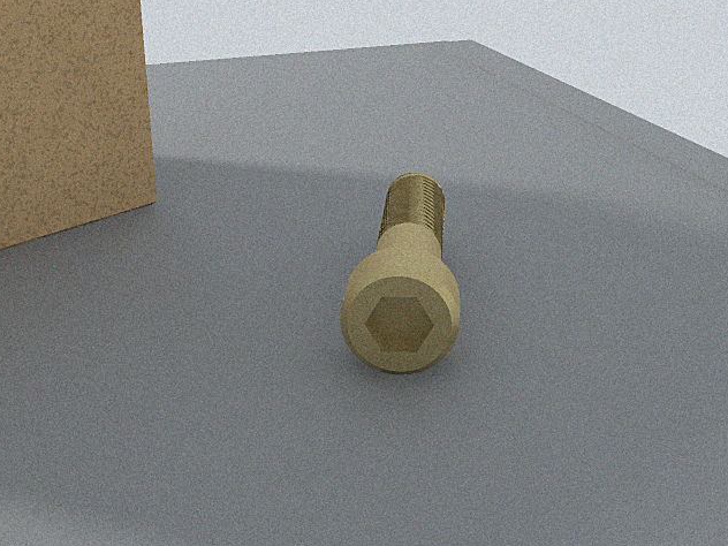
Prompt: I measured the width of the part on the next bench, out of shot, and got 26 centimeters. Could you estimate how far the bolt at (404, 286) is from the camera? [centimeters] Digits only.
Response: 18.9

